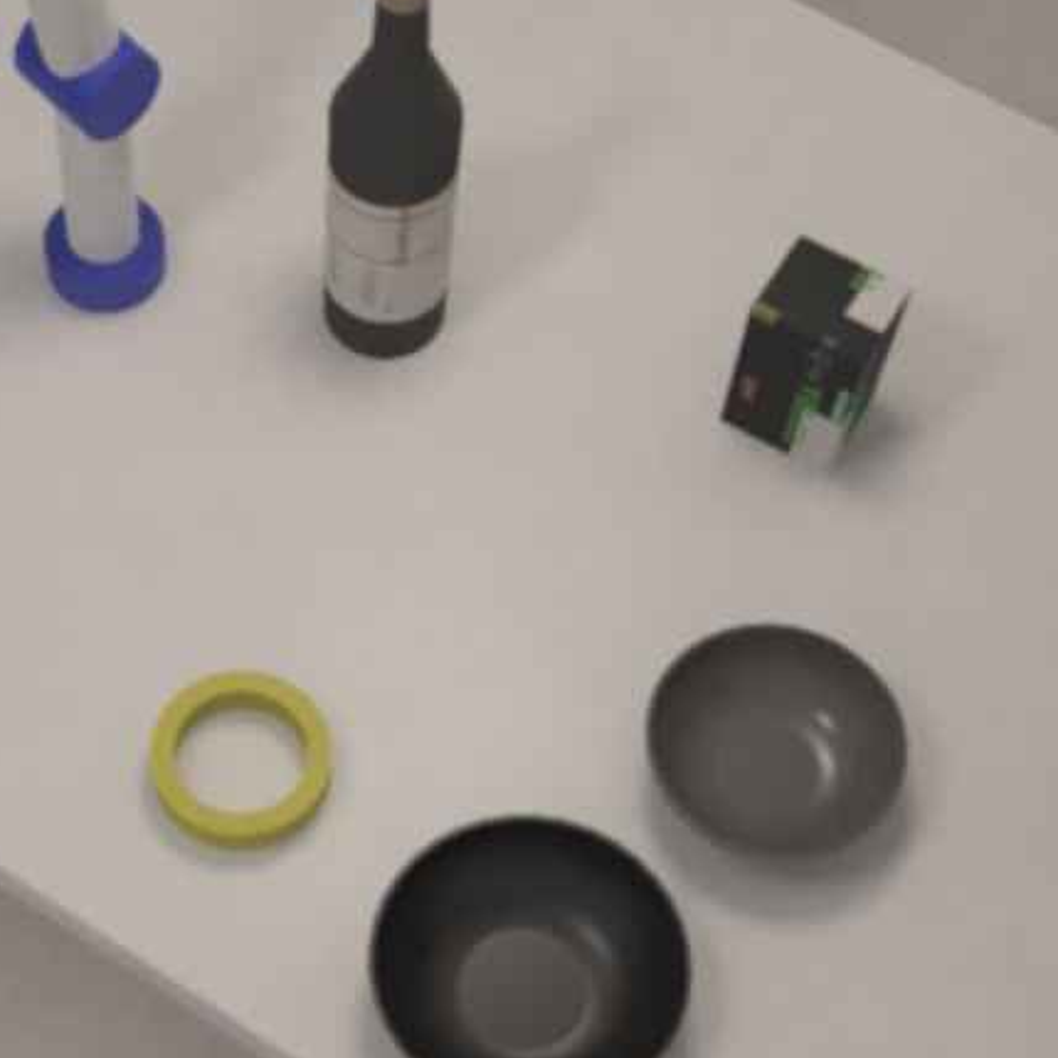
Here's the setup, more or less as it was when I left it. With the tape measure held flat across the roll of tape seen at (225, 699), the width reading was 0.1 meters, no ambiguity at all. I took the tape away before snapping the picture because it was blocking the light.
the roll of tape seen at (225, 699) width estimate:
0.1 meters
